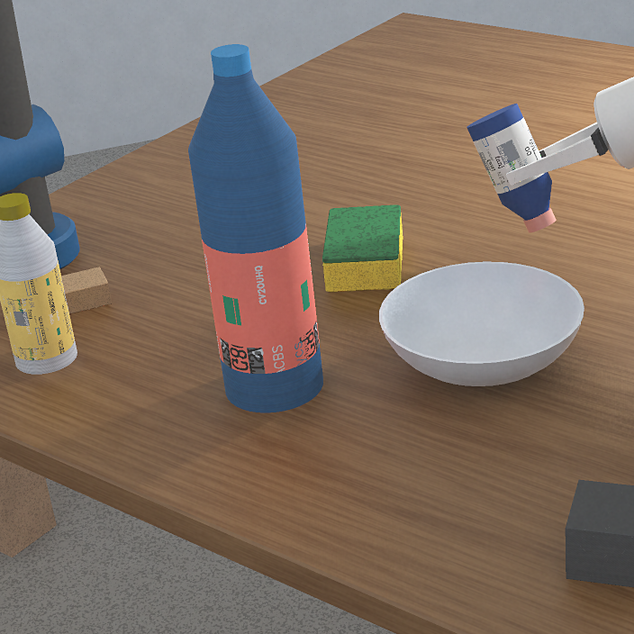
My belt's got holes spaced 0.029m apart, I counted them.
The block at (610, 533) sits 0.968m from the camera.
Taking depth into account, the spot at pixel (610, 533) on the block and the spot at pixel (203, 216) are 0.419m apart.
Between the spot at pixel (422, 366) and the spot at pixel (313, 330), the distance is 0.1m.
